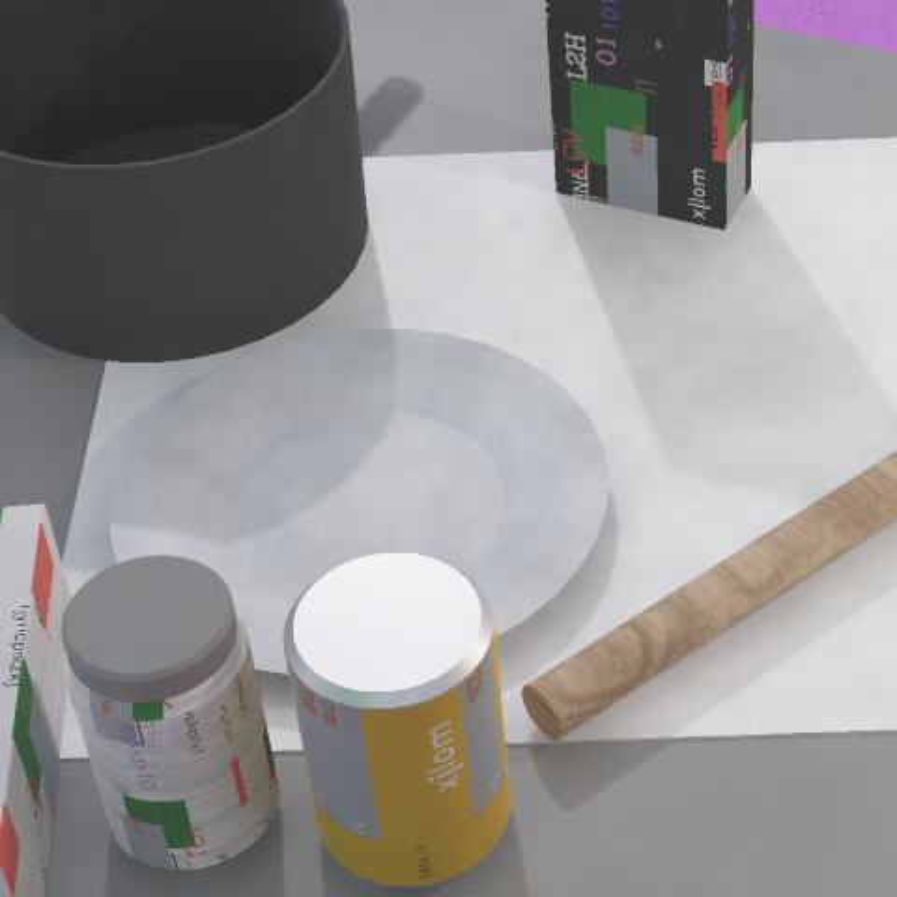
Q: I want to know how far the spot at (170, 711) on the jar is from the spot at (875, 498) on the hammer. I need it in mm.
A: They're about 321 millimetres apart.
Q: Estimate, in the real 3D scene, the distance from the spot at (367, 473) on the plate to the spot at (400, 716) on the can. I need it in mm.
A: The distance is about 246 millimetres.
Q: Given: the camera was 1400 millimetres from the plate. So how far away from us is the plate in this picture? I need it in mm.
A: Based on your figure, 1400 millimetres.
